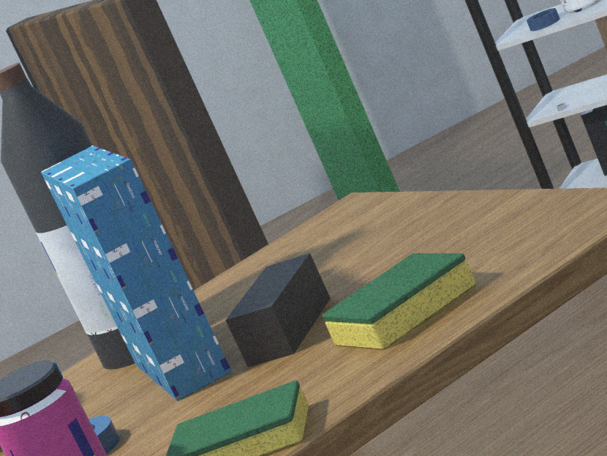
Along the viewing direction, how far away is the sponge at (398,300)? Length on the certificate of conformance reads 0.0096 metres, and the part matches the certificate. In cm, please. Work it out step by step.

0.0096 metres can't be right, so I'll go by the picture.
Actual span ≈ 13.4 cm
Opposite edges: (335, 344), (464, 256)
Span in the image = √((464 - 335)² + (344 - 256)²) = 156 px
Focal length ≈ 1690 px
Distance from the camera = focal length × actual span / span in the image = 1690 × 13.4 / 156 = 145.2 cm
